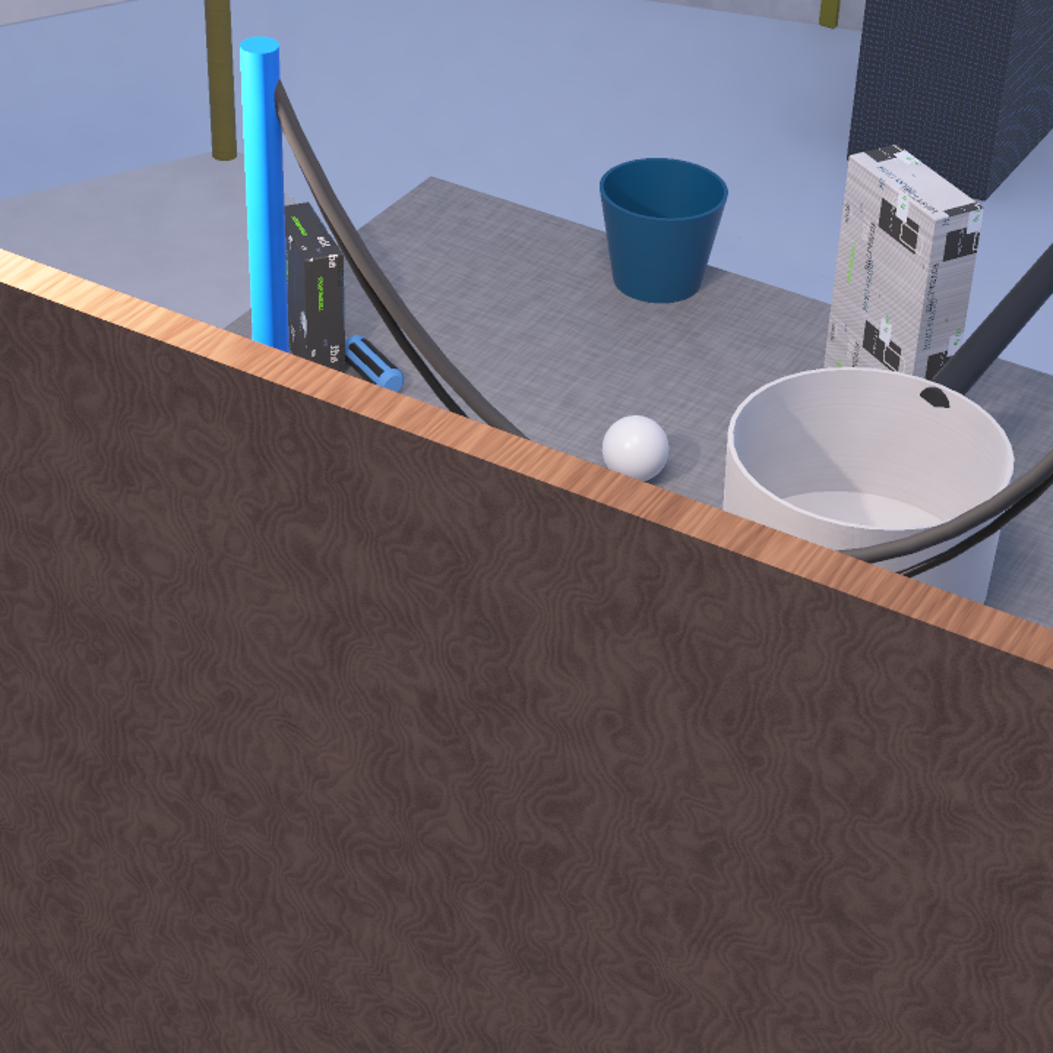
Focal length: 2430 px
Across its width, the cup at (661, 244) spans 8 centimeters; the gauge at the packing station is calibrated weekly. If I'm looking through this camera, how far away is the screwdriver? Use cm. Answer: ~168 centimeters.
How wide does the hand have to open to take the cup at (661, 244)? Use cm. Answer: 8 centimeters.
